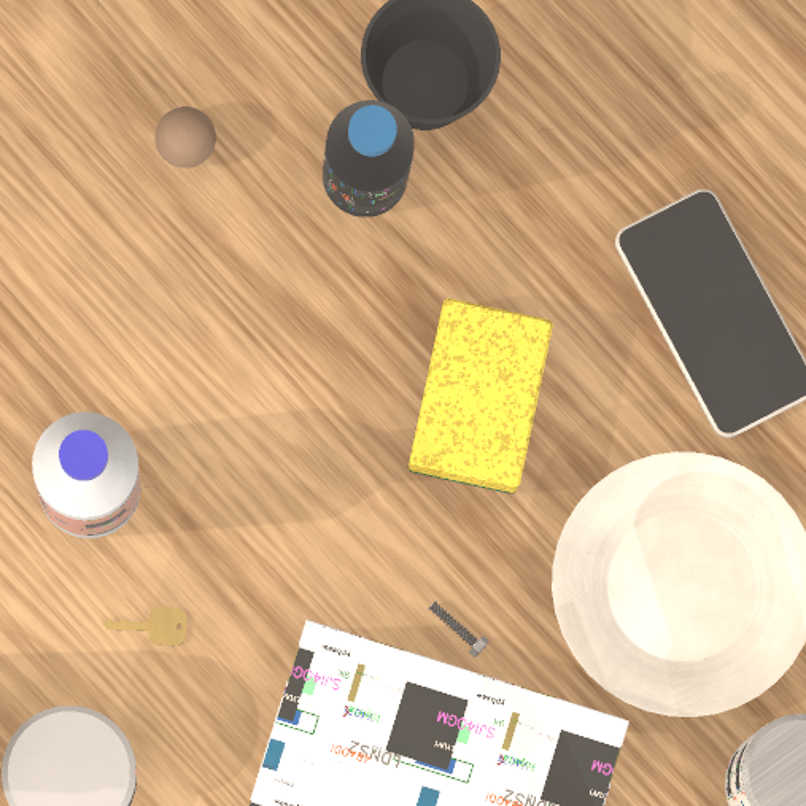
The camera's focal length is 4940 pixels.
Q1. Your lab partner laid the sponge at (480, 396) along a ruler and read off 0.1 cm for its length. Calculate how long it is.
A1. That 0.1 cm doesn't fit this picture. I'd estimate 11 cm.

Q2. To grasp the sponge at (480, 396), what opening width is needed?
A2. 7 cm

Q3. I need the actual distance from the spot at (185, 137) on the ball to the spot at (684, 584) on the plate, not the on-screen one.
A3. 43 cm

